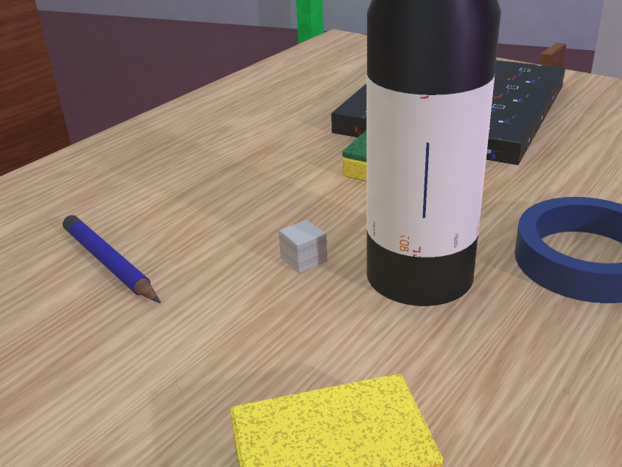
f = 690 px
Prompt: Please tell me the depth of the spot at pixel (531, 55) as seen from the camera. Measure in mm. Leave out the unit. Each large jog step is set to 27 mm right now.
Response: 3173

